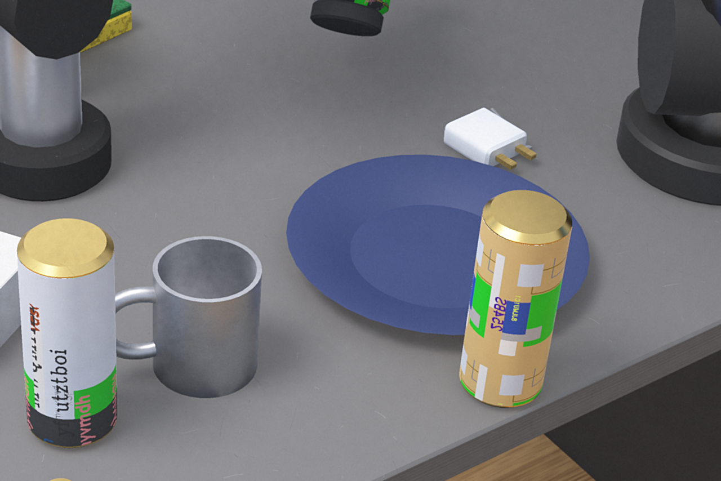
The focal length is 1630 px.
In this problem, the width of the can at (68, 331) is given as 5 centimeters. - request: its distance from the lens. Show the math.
Real size = 5.0 cm (your figure)
Endpoints: (22, 334), (115, 331)
Size in pixels = sqrt((115 - 22)**2 + (334 - 331)**2) = 93 px
Distance from the camera = focal length * real size / size in pixels = 1630 * 5.0 / 93 = 87.6 cm
